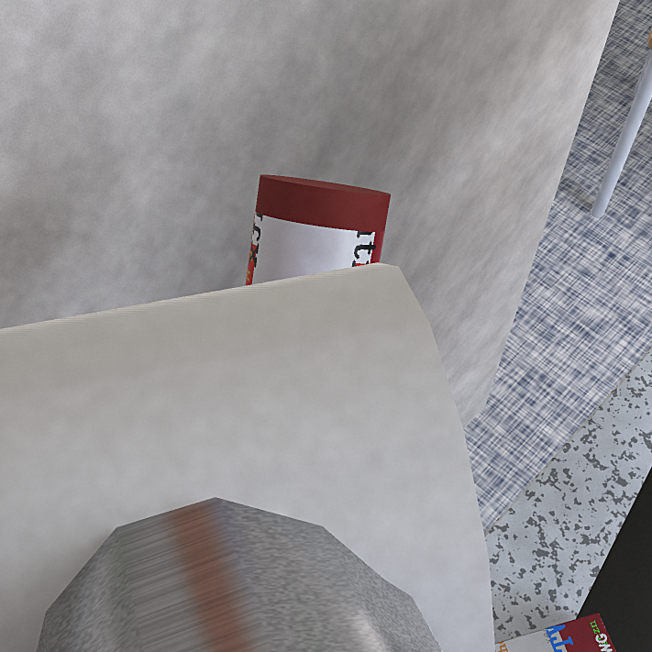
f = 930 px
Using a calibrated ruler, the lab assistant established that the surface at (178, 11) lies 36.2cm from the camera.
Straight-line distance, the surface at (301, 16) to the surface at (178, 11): 8cm.
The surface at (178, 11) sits 36.2cm from the camera.
